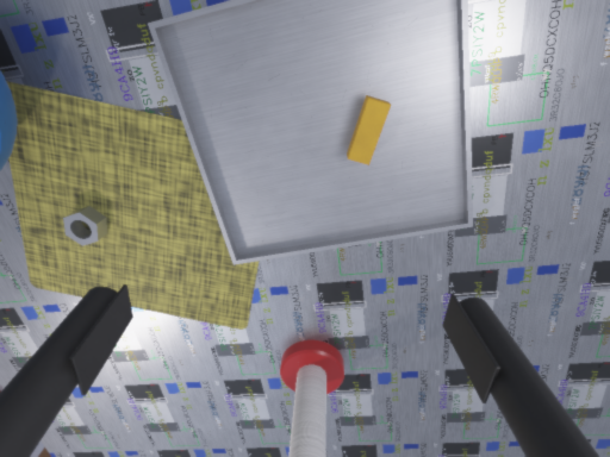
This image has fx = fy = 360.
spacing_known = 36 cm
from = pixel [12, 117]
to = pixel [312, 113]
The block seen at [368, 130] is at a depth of 44 cm.
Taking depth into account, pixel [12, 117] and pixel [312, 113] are 36 cm apart.
